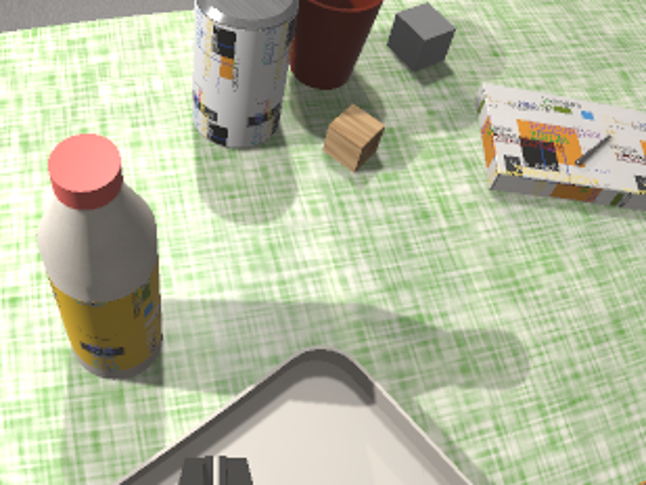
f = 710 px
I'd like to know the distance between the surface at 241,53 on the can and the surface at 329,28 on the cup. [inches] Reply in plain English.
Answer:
The distance from the surface at 241,53 on the can to the surface at 329,28 on the cup is 4 inches.
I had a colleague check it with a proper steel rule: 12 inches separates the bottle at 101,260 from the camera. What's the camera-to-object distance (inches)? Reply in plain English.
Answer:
Along the camera's viewing axis, the bottle at 101,260 is 12 inches out.
